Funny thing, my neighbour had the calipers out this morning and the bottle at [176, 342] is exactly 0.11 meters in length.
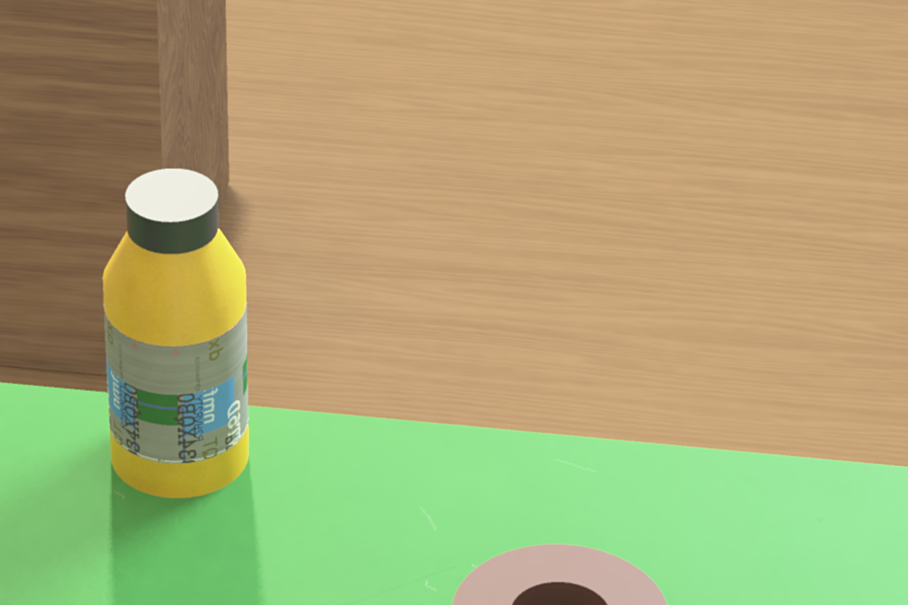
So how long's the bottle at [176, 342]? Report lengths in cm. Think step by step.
Physical size: about 11.0 cm (as stated)
There's nothing to calculate: the length is 11.0 cm.
